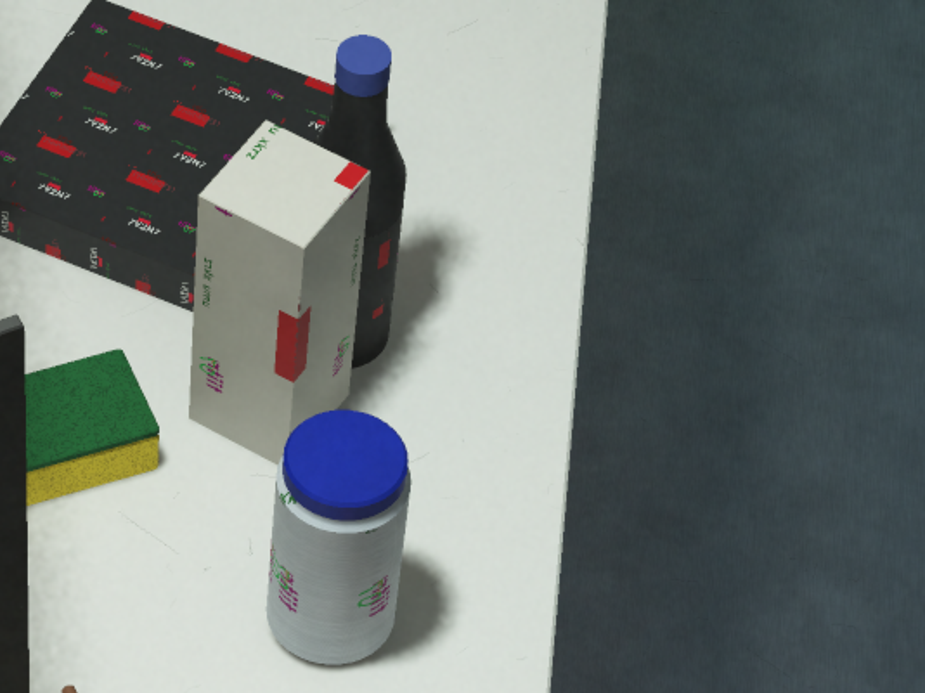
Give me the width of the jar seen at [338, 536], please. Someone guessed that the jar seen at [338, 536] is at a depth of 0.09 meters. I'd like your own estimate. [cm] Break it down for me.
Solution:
Depth ≈ 196.4 cm
Edges: (273, 529), (402, 545)
Apparent span = √((402 - 273)² + (545 - 529)²) = 130 px
Focal length ≈ 3690 px
Physical span = depth × apparent span / focal length = 196.4 × 130 / 3690 = 6.9 cm
